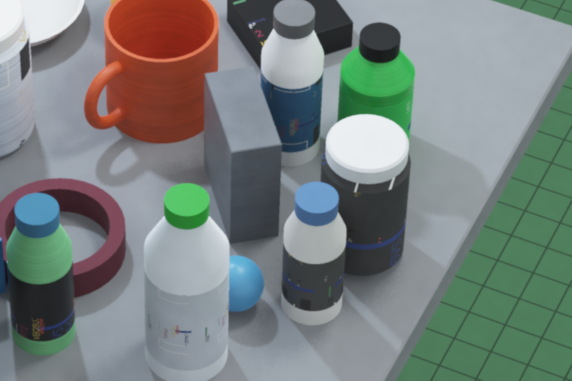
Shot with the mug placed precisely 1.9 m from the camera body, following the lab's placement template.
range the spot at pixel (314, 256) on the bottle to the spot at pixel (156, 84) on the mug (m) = 0.2
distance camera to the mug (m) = 1.9
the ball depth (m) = 1.8
